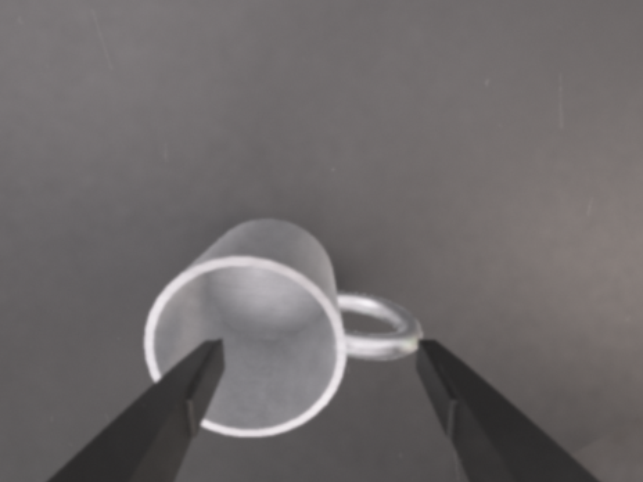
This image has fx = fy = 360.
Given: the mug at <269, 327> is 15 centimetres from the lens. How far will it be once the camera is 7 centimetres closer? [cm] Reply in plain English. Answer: That comes to 8 centimetres.
